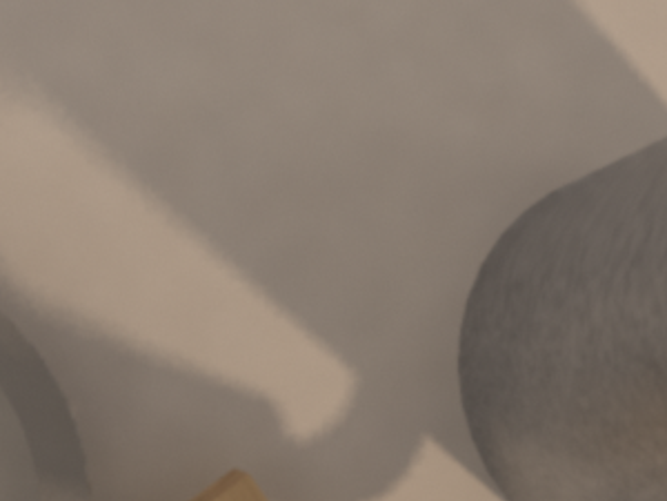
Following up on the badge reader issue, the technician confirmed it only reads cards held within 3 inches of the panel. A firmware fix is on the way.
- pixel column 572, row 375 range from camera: 6 inches
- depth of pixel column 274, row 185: 8 inches
